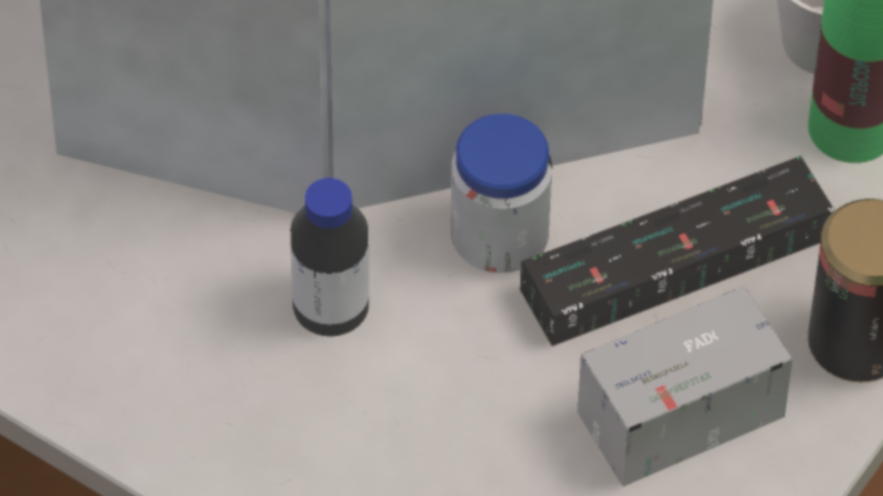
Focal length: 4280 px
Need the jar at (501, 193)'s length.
close to 0.11 m

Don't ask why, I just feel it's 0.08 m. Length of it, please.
About 0.11 m, I think.

